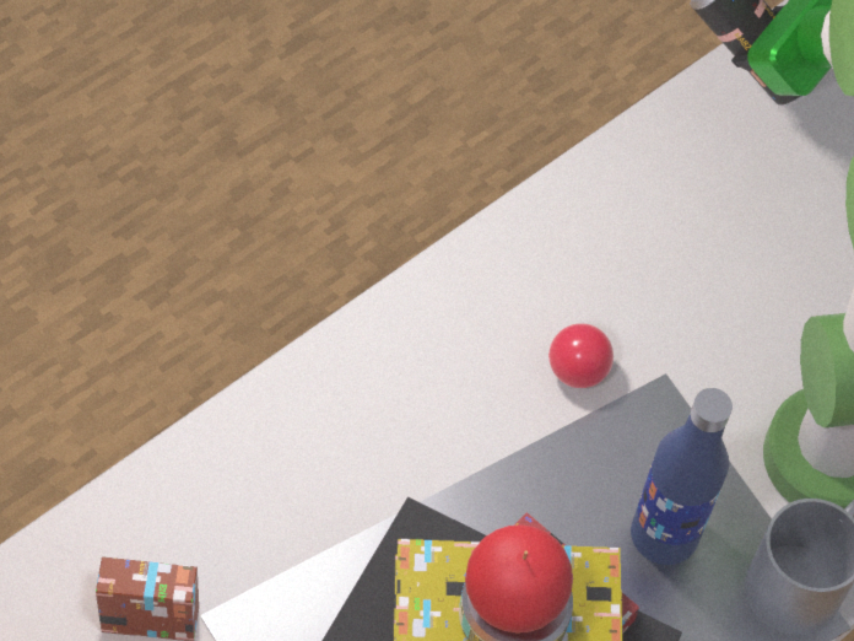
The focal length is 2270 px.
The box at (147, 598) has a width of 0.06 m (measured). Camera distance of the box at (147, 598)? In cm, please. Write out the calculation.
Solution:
Actual size = 6.0 cm (your figure)
Endpoints: (96, 594), (198, 604)
Size in the image = sqrt((198 - 96)^2 + (604 - 594)^2) = 102 px
Depth = focal length * actual size / size in the image = 2270 * 6.0 / 102 = 133.5 cm
